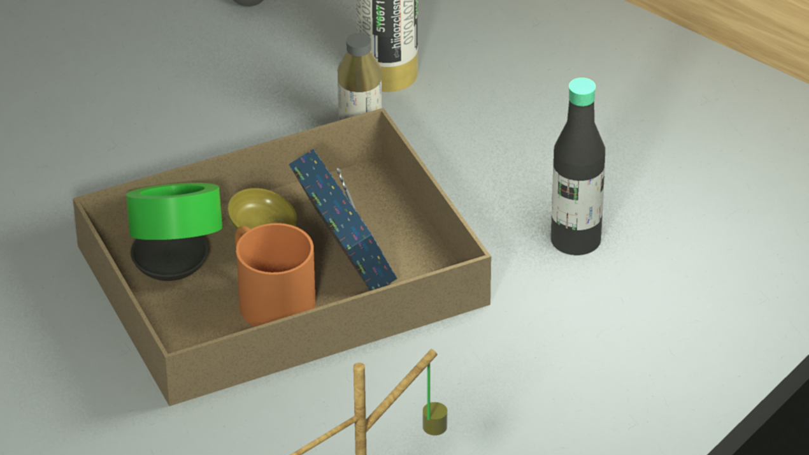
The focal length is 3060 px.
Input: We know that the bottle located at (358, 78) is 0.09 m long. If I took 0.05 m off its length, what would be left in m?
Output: 0.04 m.
